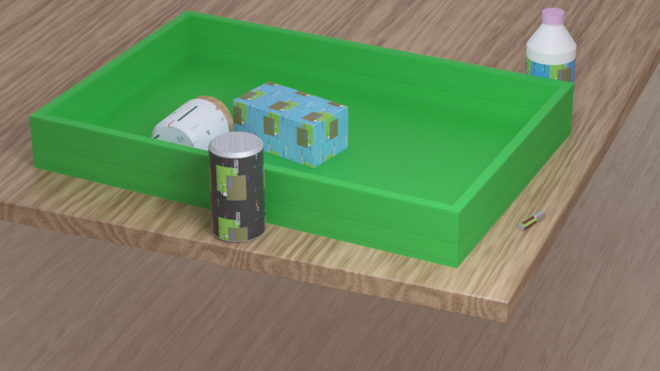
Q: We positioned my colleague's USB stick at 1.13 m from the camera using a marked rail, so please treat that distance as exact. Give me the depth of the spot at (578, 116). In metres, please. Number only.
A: 2.42
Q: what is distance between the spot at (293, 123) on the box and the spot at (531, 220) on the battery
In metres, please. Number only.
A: 0.35
